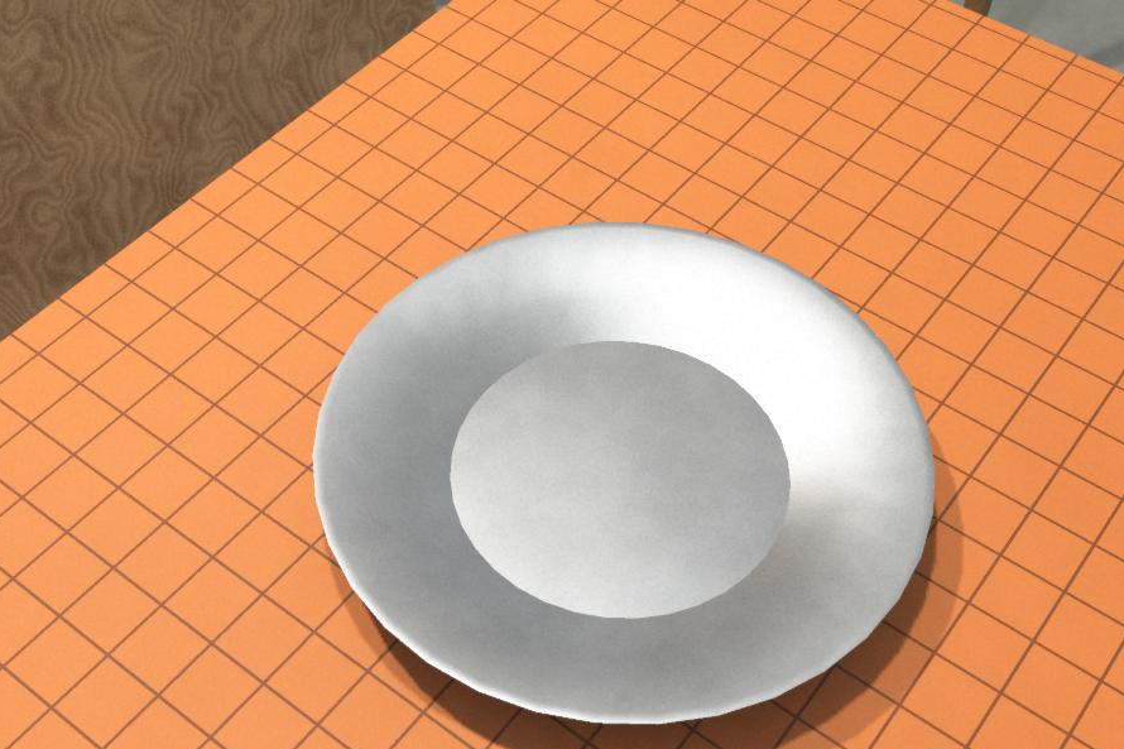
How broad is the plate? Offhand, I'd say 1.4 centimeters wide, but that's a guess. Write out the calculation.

Distance from the camera ≈ 39.2 cm
Opposite edges: (313, 473), (933, 473)
Apparent span = 933 - 313 = 620 px
Focal length ≈ 1330 px
Physical span = distance from the camera * apparent span / focal length = 39.2 * 620 / 1330 = 18.3 cm
